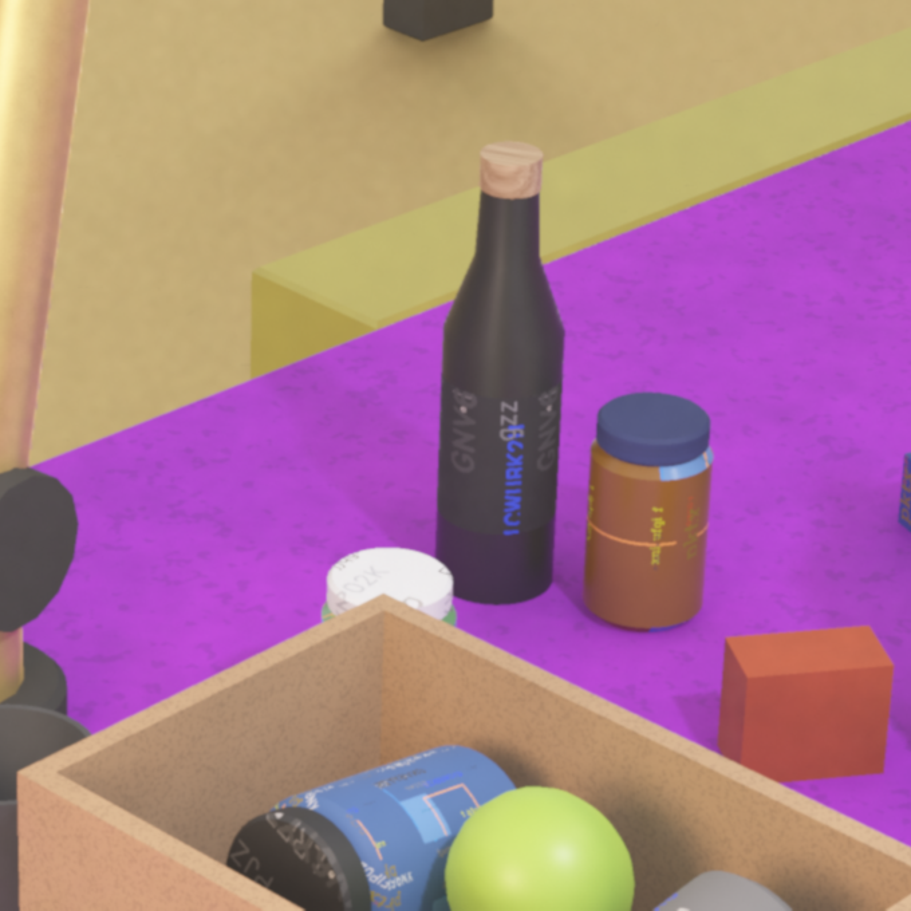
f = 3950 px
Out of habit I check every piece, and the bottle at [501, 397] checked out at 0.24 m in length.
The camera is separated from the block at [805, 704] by 1.84 m.
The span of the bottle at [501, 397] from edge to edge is 0.06 m.
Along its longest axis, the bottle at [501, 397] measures 0.24 m.
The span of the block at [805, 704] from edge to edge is 0.08 m.
